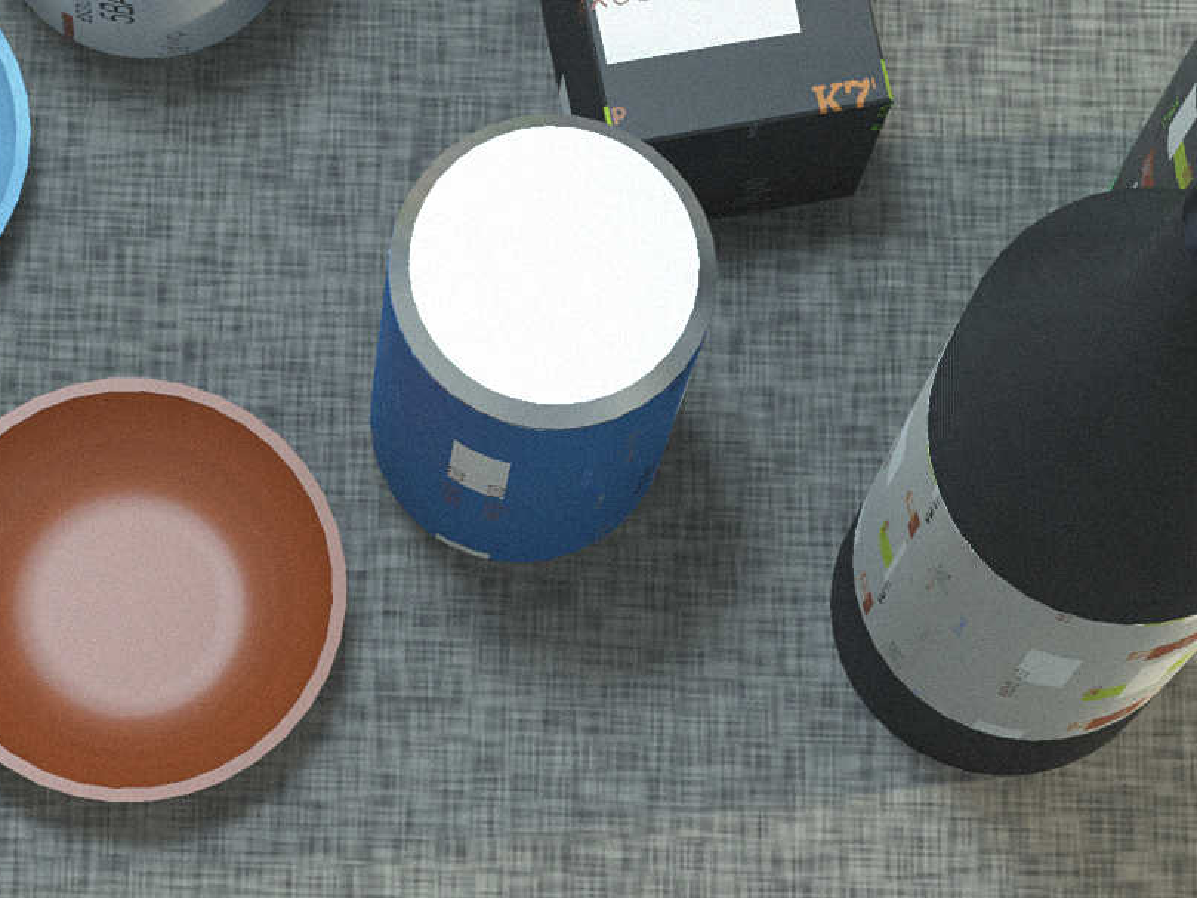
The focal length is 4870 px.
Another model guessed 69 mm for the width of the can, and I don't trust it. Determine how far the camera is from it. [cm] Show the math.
Real span ≈ 6.3 cm
Opposite edges: (383, 304), (690, 373)
Span in pixels = sqrt((690 - 383)^2 + (373 - 304)^2) = 315 px
Depth = focal length * real span / span in pixels = 4870 * 6.3 / 315 = 97.4 cm
